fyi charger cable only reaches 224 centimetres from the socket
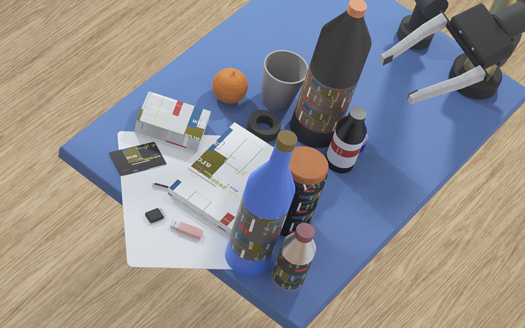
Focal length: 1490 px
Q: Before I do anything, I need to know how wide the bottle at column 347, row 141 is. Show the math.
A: Depth ≈ 255.9 cm
Edges: (334, 134), (361, 145)
Size in the image = sqrt((361 - 334)^2 + (145 - 134)^2) = 29 px
True size = depth * size in the image / focal length = 255.9 * 29 / 1490 = 5.0 cm
